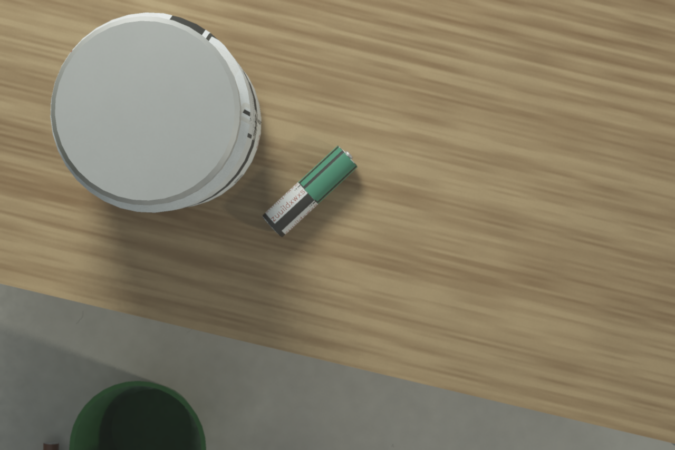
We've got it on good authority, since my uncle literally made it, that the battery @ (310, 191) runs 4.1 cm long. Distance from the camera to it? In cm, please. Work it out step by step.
Physical span: about 4.1 cm, as given
Endpoints: (271, 226), (350, 153)
Apparent span = sqrt((350 - 271)^2 + (226 - 153)^2) = 108 px
Focal length: about 1600 px
Depth = focal length * physical span / apparent span = 1600 * 4.1 / 108 = 60.7 cm
